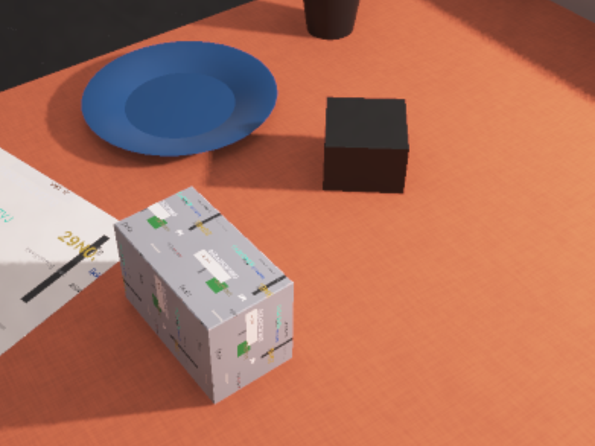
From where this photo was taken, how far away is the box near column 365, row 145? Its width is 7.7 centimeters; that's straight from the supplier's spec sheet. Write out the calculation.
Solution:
True span ≈ 7.7 cm (from the question)
Endpoints: (324, 143), (408, 146)
Apparent span = √((408 - 324)² + (146 - 143)²) = 84 px
Focal length ≈ 860 px
Distance from the camera = focal length · true span / apparent span = 860 · 7.7 / 84 = 78.8 cm
